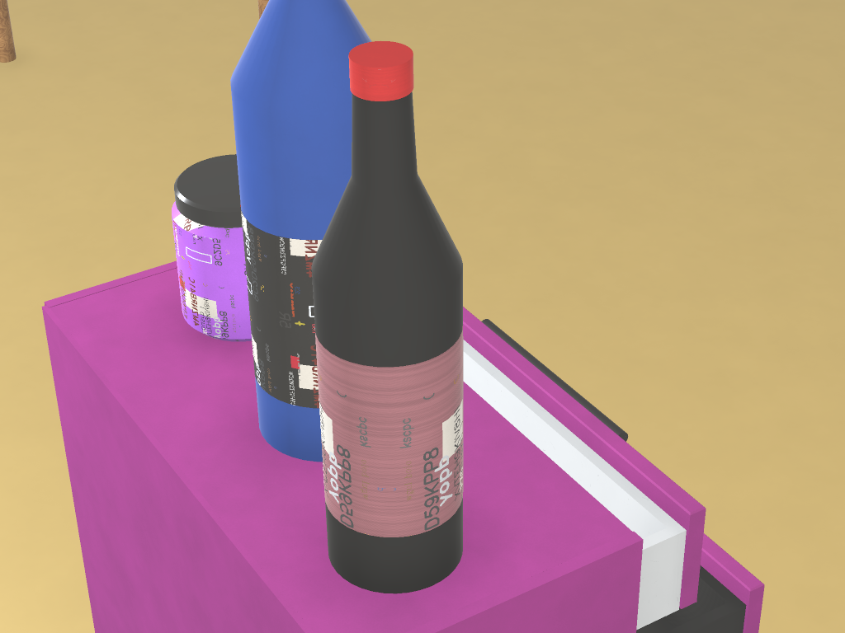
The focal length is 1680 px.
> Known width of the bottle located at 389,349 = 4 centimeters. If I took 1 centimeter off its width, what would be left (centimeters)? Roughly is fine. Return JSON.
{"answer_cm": 3}
